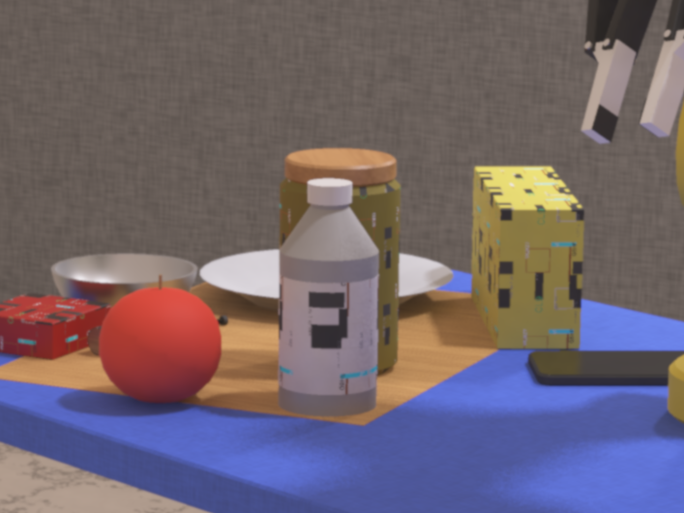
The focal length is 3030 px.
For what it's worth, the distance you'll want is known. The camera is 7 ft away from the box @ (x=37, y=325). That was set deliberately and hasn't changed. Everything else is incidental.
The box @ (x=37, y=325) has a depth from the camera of 7 ft.
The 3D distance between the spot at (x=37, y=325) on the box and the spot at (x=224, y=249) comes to 13 ft.
